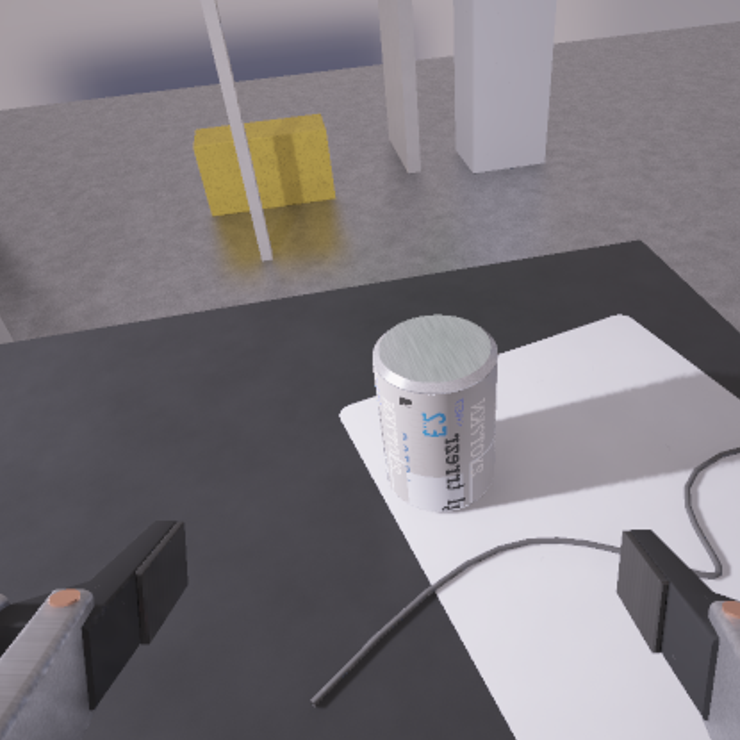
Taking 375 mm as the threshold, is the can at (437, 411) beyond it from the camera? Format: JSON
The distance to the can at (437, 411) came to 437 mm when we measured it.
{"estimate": true}

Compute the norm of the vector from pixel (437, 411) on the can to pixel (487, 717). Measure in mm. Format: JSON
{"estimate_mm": 194}

